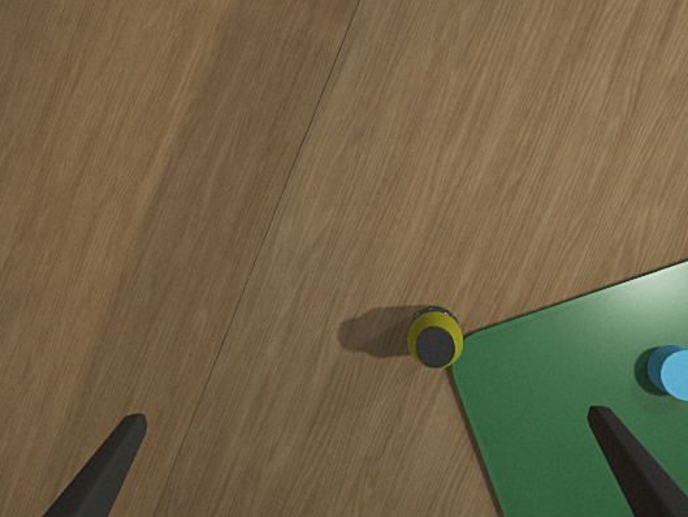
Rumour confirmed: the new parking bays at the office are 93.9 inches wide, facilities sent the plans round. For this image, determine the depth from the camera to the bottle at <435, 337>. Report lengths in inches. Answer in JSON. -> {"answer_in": 14.4}
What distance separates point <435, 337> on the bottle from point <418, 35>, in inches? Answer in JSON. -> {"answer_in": 12}
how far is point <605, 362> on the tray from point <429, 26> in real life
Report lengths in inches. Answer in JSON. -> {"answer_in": 14.4}
